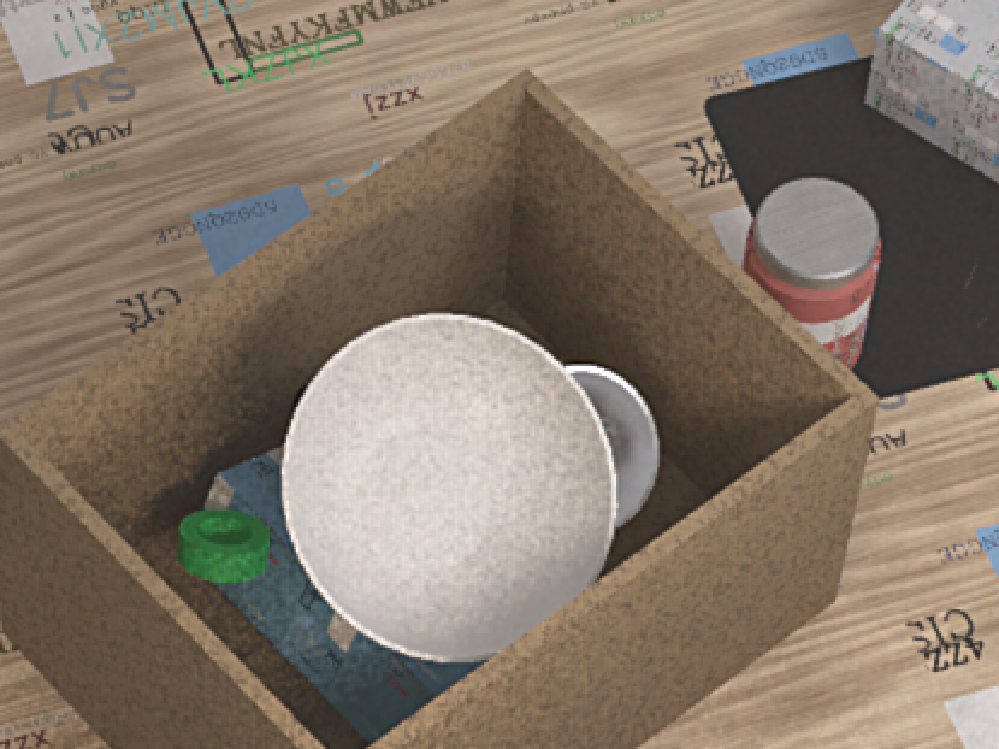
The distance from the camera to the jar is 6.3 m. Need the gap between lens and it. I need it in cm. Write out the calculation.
Depth ~ 630.0 cm (as stated)
So the depth is 630.0 cm.
